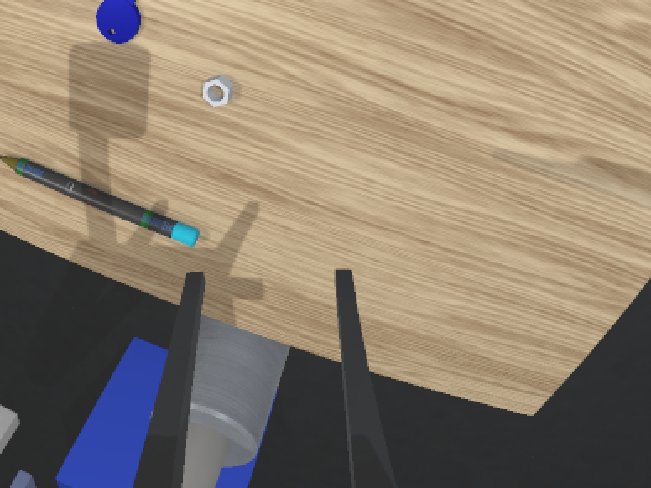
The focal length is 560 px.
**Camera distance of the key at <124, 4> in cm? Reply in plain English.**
Relative to the camera, the key at <124, 4> sits at a depth of 23.8 cm.

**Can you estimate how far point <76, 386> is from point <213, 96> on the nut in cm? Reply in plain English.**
Straight-line distance, point <213, 96> on the nut to point <76, 386>: 203 cm.

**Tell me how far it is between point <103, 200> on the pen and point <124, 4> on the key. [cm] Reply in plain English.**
In the real scene, point <103, 200> on the pen and point <124, 4> on the key are separated by 11.7 cm, point to point.

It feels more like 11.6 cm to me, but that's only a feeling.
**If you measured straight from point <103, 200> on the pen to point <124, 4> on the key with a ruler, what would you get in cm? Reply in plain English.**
A straight line from point <103, 200> on the pen to point <124, 4> on the key would be 11.7 cm long.

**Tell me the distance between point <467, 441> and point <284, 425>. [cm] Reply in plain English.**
As the crow flies, point <467, 441> to point <284, 425> is 60.2 cm.

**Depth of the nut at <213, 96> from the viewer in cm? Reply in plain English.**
The camera sees the nut at <213, 96> at a depth of 26.2 cm.

